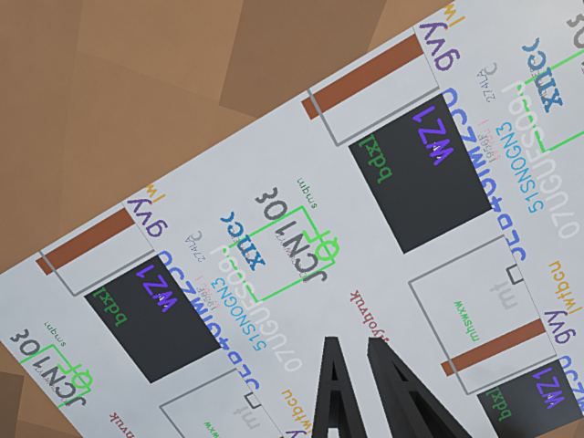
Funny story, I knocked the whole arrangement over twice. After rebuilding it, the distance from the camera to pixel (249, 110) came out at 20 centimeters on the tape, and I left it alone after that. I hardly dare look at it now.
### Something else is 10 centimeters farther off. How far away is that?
30 centimeters

